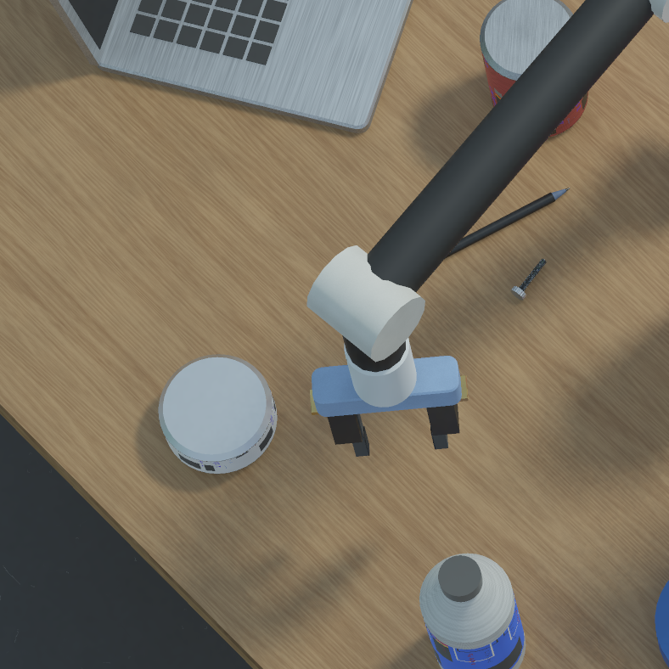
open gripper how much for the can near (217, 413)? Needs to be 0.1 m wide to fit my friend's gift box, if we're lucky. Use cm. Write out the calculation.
Depth ≈ 323.5 cm
Edge pixels: (165, 436), (270, 391)
Size in pixels = √((270 - 165)² + (436 - 391)²) = 114 px
Focal length ≈ 4380 px
Actual size = depth · size in pixels / focal length = 323.5 · 114 / 4380 = 8.4 cm
